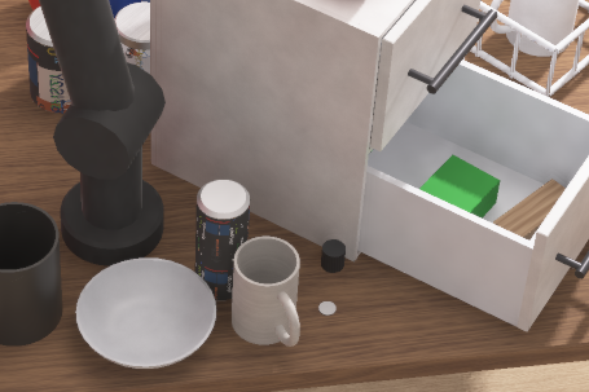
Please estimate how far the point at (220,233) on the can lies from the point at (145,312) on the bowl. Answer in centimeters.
Roughly 13 cm.
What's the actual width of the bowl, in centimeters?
Roughly 14 cm.
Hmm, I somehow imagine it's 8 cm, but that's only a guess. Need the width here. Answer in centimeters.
Roughly 14 cm.
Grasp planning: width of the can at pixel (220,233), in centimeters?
Roughly 5 cm.
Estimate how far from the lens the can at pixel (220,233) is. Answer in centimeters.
Roughly 190 cm.
